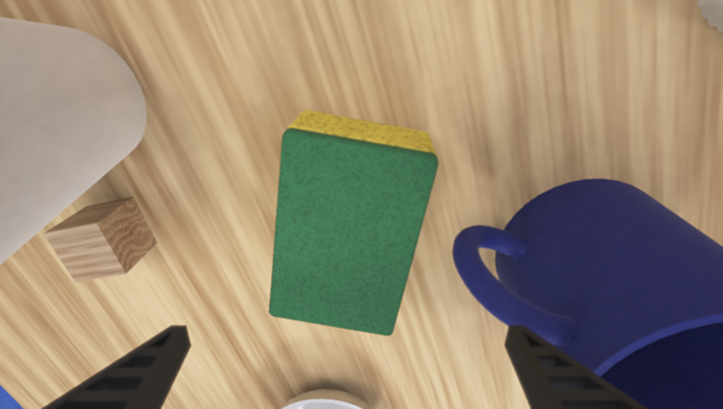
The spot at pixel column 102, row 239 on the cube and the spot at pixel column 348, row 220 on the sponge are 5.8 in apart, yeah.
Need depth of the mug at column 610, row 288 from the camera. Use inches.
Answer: Approx. 6.2 in.
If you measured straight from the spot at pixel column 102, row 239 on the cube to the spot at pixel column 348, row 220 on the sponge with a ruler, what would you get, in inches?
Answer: 5.8 in.
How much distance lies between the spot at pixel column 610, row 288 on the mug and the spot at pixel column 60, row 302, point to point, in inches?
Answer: Approx. 14.3 in.
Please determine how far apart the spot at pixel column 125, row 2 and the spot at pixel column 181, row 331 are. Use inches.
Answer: Approx. 6.9 in.
